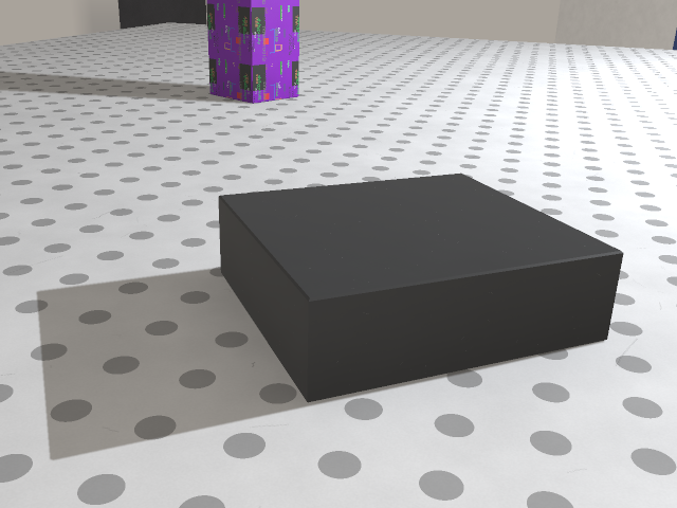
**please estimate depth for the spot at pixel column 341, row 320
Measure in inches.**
10in

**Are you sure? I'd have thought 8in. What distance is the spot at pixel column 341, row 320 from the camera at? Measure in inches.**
10in

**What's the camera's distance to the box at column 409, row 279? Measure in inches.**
10in

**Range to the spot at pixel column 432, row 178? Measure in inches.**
15in

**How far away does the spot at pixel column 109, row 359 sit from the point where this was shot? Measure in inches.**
11in

